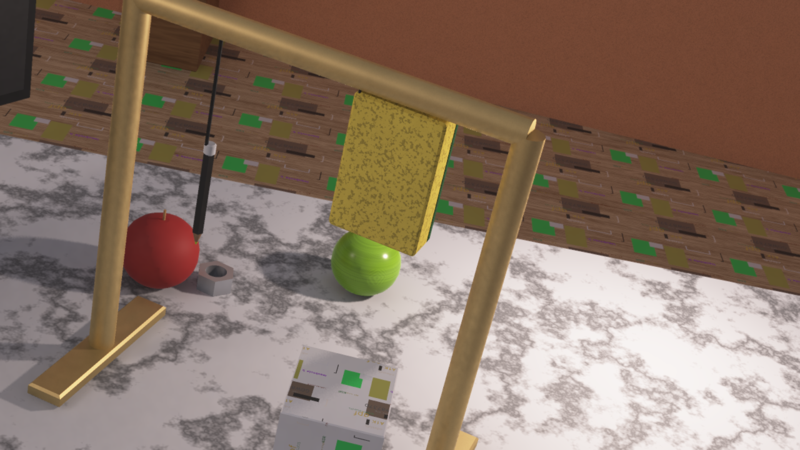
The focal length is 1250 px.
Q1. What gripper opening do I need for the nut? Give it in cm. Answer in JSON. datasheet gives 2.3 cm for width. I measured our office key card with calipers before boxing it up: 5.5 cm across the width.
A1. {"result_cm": 2.3}

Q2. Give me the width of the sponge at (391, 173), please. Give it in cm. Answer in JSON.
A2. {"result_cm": 5.5}

